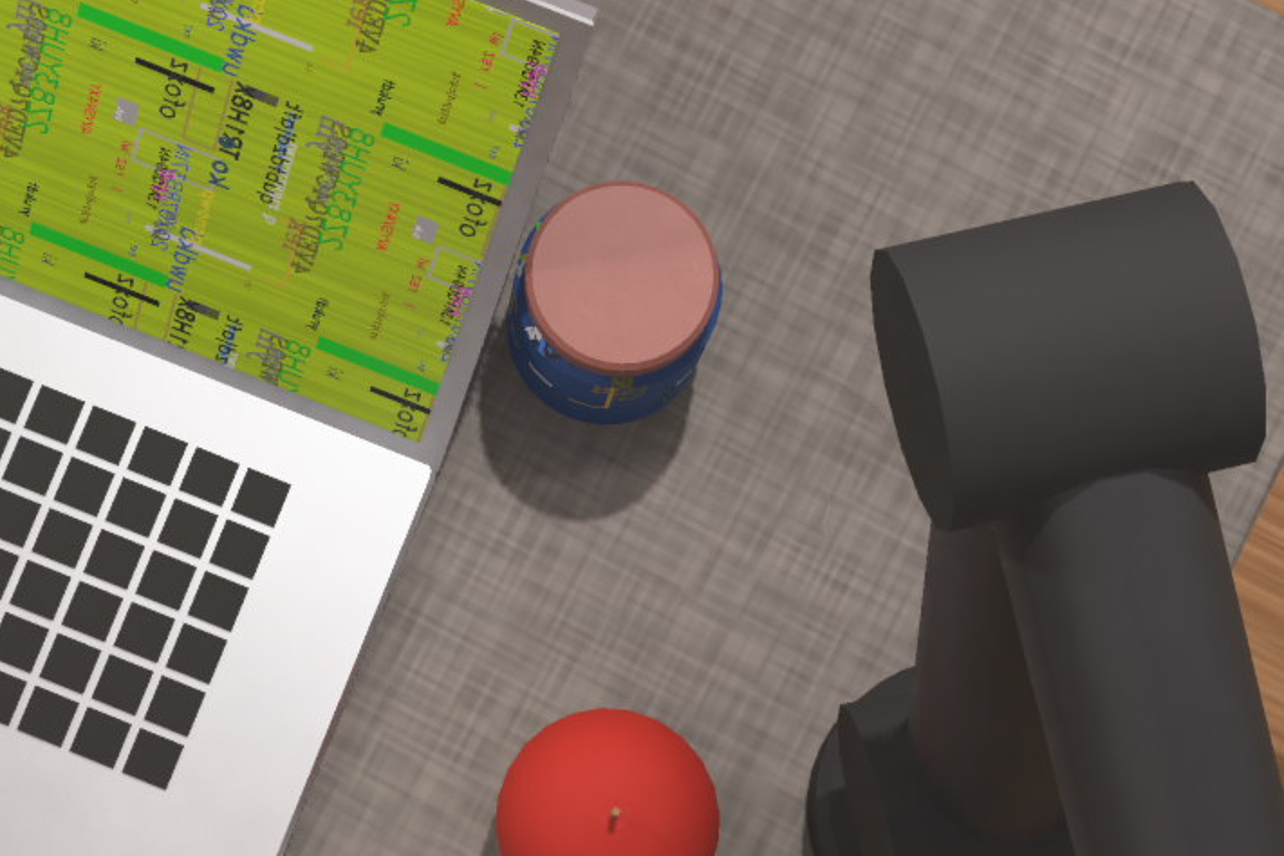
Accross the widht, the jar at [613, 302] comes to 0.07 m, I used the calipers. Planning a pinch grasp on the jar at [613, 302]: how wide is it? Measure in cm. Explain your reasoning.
Physical size ≈ 7.0 cm, as given
There's nothing to calculate: the width is 7.0 cm.
